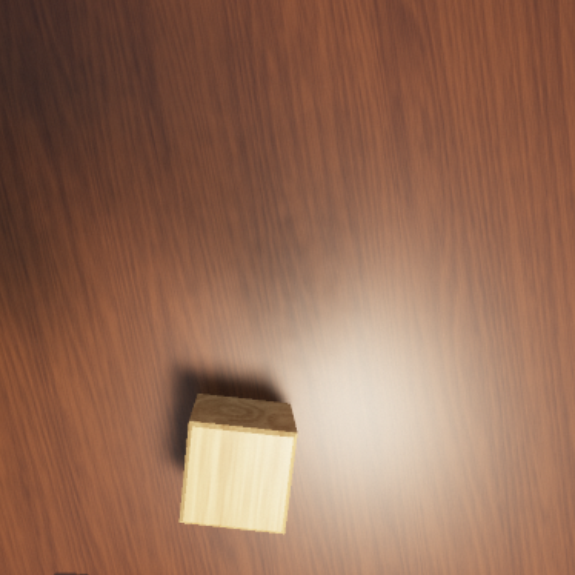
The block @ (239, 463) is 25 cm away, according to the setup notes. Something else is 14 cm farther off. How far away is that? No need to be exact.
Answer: That would be 39 cm.
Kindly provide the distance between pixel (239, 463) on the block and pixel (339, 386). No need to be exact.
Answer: I get 7 cm.
